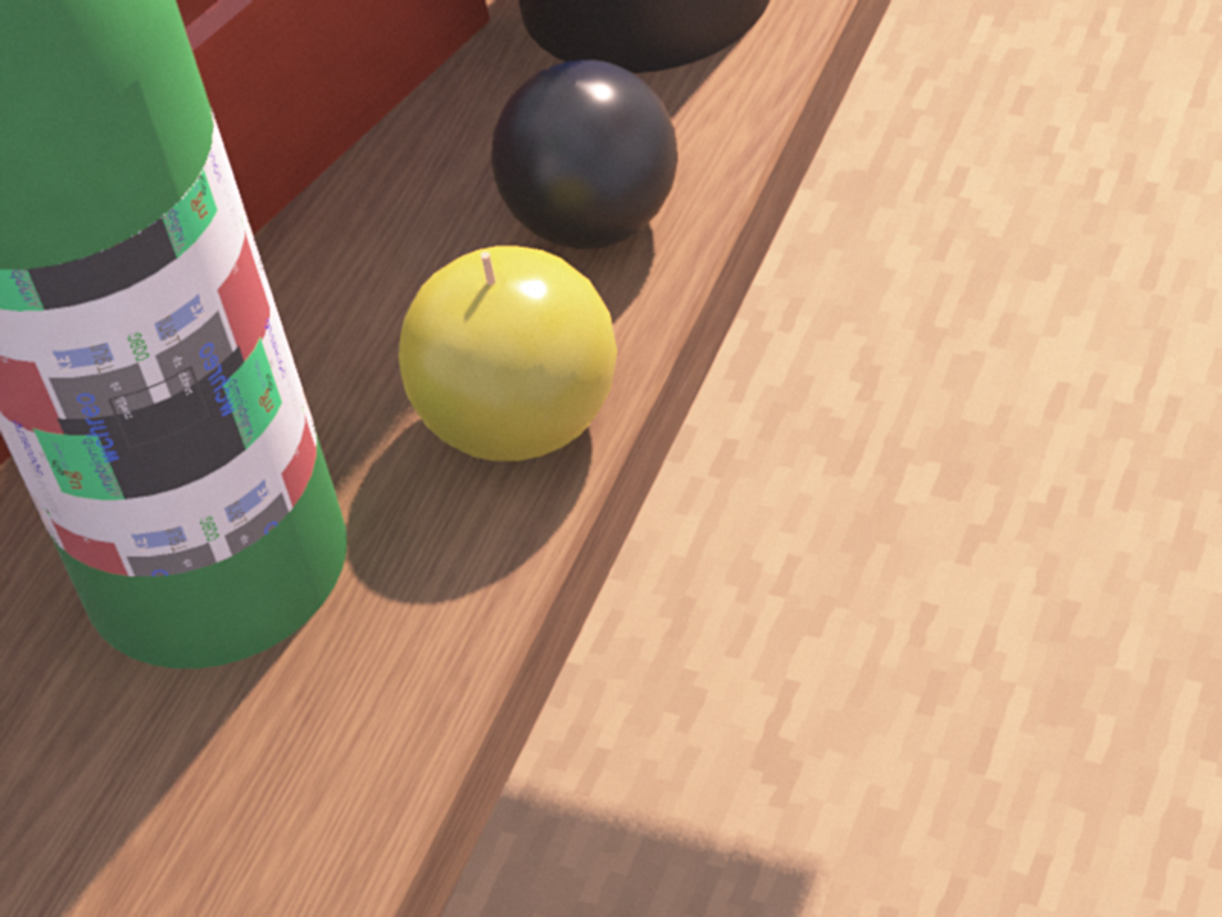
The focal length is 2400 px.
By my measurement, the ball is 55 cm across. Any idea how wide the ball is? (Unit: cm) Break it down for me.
55 cm can't be right, so I'll go by the picture.
Depth: about 71.7 cm
Endpoints: (518, 220), (650, 88)
Size in the image = sqrt((650 - 518)^2 + (220 - 88)^2) = 187 px
True size = depth * size in the image / focal length = 71.7 * 187 / 2400 = 5.6 cm
